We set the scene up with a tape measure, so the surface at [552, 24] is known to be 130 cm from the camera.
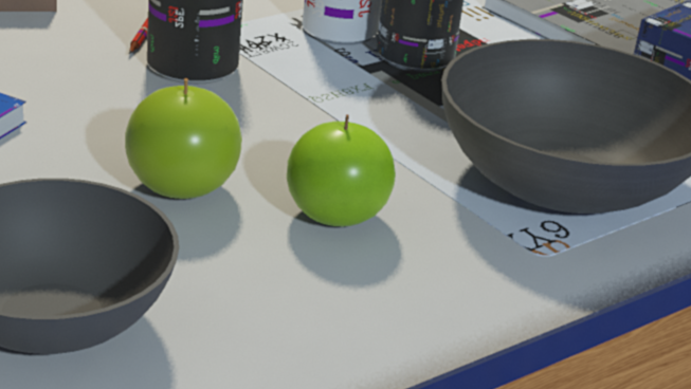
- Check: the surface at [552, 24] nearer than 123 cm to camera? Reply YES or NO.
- NO
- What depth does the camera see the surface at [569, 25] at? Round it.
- 129 cm
